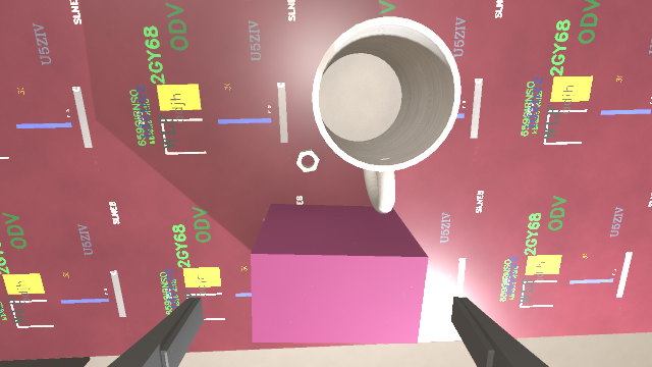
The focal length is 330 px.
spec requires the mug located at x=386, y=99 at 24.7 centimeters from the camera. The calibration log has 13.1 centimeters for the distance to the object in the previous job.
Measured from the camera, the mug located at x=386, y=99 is 25.2 centimeters away.
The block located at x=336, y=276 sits 19.1 centimeters from the camera.
